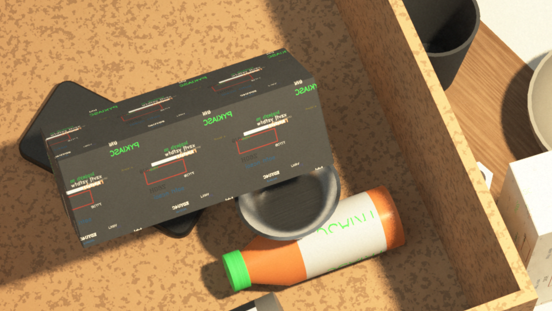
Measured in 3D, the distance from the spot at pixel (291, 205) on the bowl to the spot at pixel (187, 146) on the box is 0.12 m.
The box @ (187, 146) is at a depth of 1.34 m.
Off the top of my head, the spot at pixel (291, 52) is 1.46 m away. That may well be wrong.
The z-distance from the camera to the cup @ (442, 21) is 1.49 m.
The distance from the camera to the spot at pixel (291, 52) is 1.53 m.
